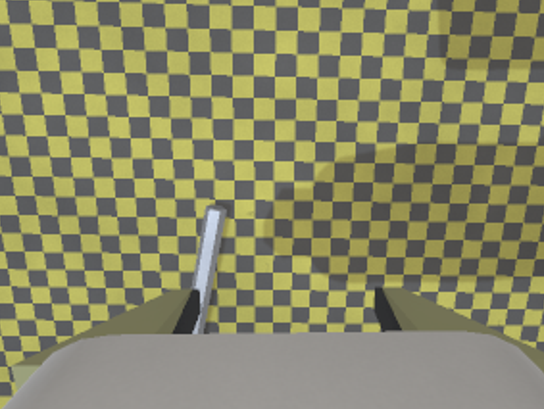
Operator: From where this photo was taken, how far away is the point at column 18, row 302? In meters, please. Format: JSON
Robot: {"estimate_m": 0.195}
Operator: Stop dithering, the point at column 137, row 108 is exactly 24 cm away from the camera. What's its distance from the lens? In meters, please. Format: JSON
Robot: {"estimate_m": 0.24}
